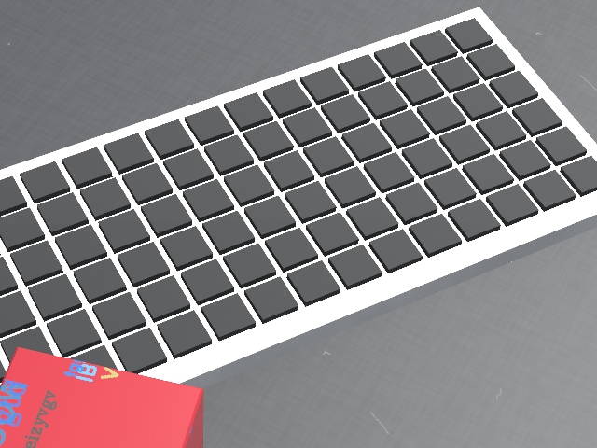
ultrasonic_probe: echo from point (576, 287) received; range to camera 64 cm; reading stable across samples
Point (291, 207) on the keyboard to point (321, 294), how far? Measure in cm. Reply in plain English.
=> 4.8 cm
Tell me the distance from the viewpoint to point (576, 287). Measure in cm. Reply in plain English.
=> It's 64 cm.
